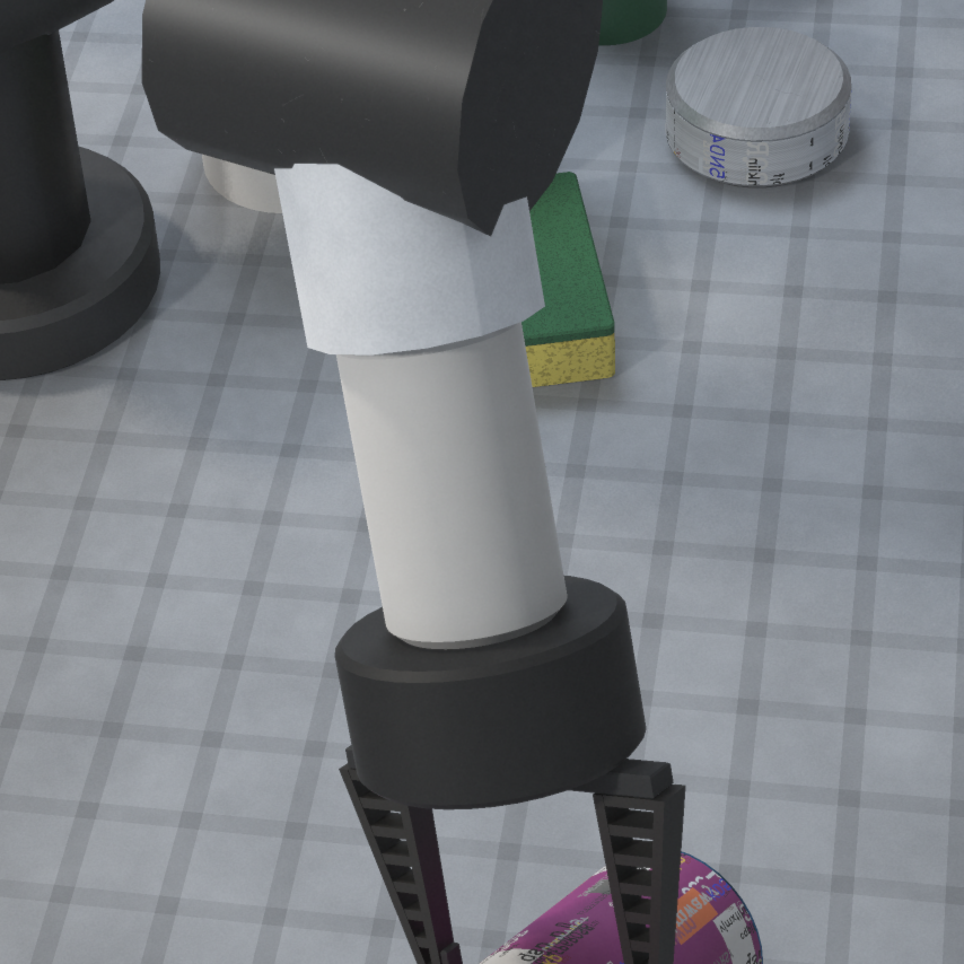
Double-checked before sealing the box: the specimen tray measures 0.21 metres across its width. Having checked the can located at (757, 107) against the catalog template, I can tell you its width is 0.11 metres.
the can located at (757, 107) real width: 0.11 metres
